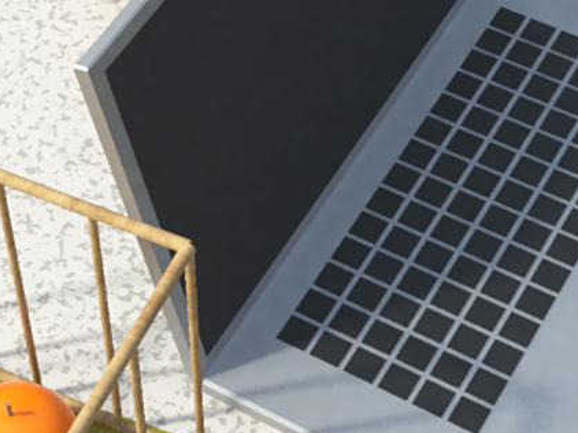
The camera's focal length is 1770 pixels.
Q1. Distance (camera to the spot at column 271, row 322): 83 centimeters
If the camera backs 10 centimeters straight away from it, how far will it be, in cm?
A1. 93

